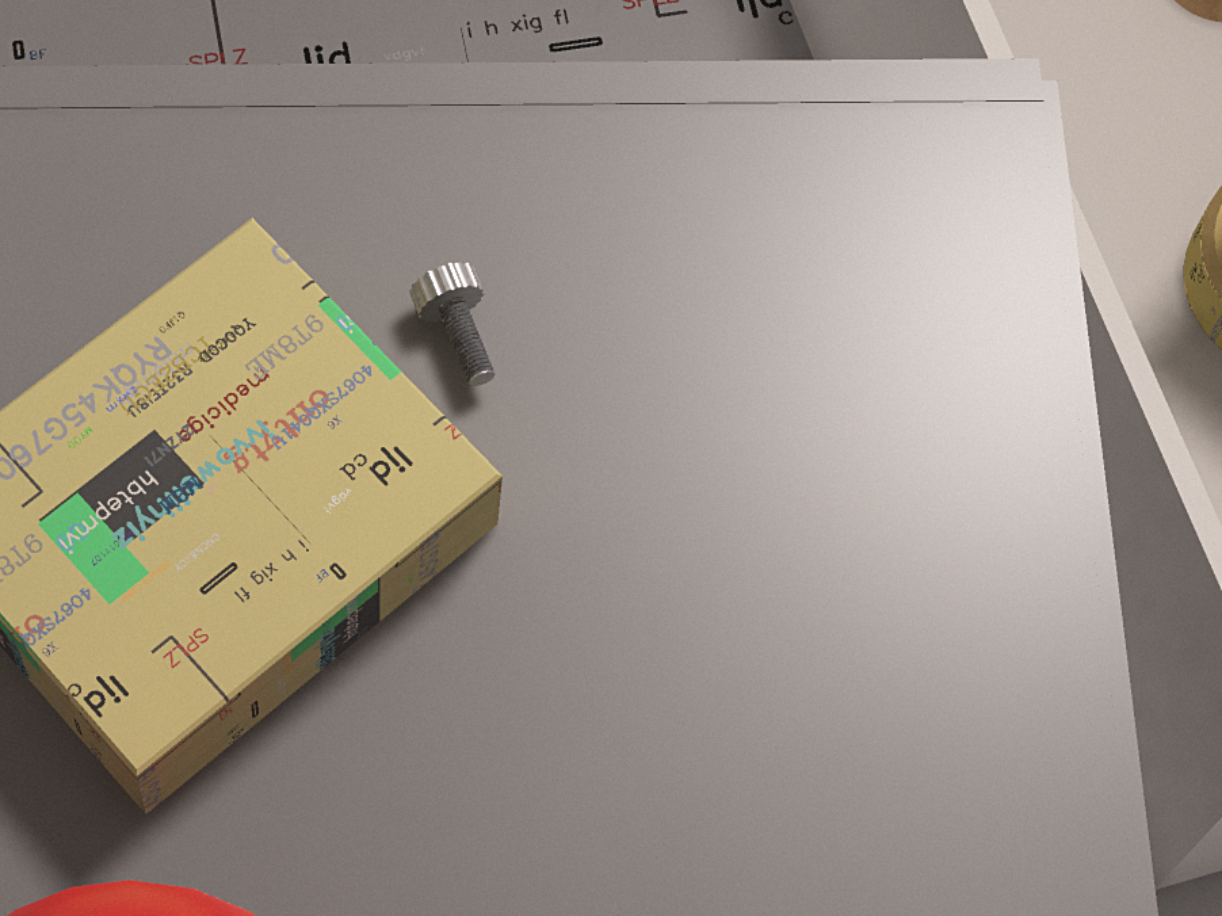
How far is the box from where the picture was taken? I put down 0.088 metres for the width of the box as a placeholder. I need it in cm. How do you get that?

True size ≈ 9.3 cm
Edge pixels: (12, 659), (383, 353)
Size in the image = √((383 − 12)² + (659 − 353)²) = 481 px
Focal length ≈ 2930 px
Depth = focal length × true size / size in the image = 2930 × 9.3 / 481 = 56.7 cm
